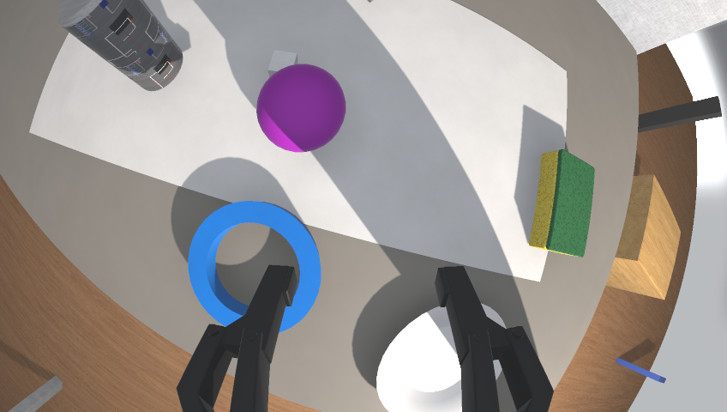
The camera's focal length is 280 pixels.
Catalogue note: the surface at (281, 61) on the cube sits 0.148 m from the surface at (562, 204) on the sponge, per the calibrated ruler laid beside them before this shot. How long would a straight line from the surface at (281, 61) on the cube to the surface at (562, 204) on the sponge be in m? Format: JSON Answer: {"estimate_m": 0.148}
